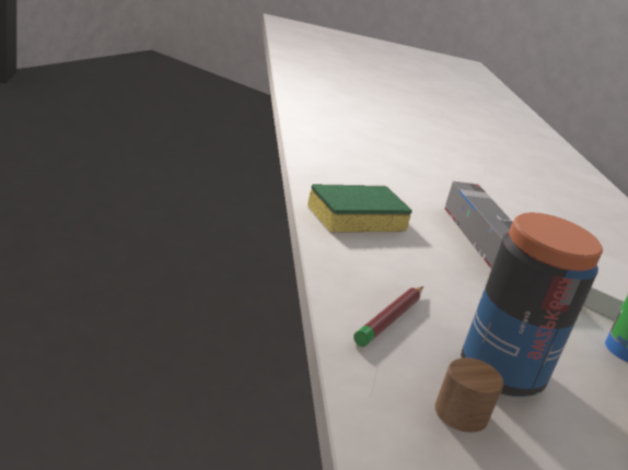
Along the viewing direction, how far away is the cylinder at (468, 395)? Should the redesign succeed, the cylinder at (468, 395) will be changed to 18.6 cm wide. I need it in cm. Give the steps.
Real span: about 4.4 cm
Endpoints: (442, 385), (495, 404)
Span in pixels = sqrt((495 - 442)^2 + (404 - 385)^2) = 56 px
Focal length: about 720 px
Depth = focal length * real span / span in pixels = 720 * 4.4 / 56 = 56.6 cm
